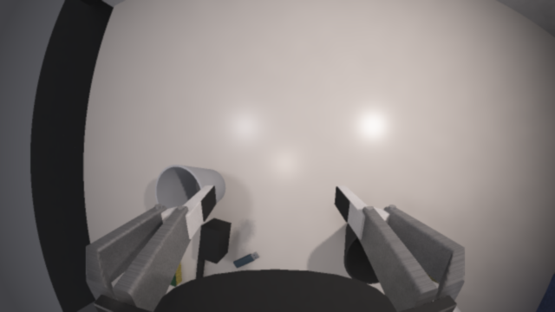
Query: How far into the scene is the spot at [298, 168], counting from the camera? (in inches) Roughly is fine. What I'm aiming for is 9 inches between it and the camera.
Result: 14 inches.
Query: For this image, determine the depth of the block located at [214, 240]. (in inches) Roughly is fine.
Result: 13 inches.
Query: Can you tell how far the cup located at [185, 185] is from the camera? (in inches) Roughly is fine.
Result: 14 inches.
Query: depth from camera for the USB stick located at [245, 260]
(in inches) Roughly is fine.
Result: 15 inches.
